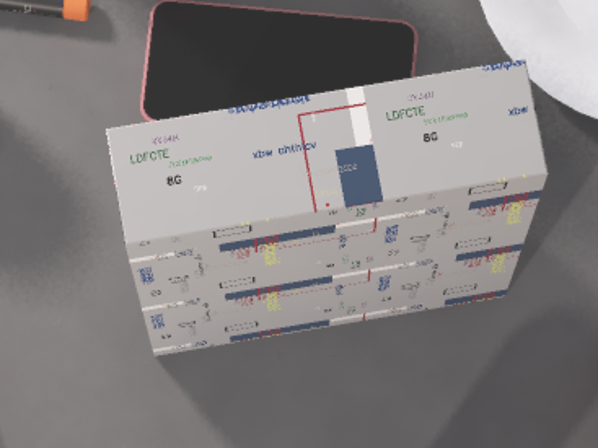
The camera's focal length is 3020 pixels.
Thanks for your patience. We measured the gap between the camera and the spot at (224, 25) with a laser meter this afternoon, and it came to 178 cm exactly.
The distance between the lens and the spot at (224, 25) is 178 cm.
